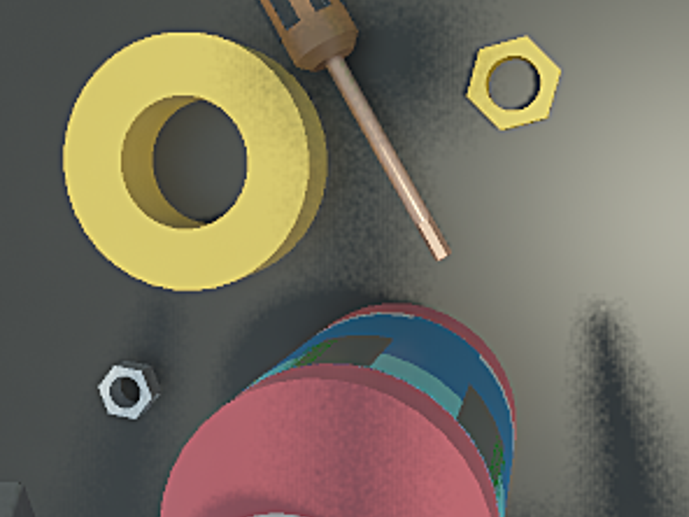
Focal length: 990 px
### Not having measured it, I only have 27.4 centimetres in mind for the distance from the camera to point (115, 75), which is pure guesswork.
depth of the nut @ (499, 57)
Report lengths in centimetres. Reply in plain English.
The camera is separated from the nut @ (499, 57) by 22.6 centimetres.

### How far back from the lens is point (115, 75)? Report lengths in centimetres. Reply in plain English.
The scene depth at point (115, 75) is 23.7 centimetres.

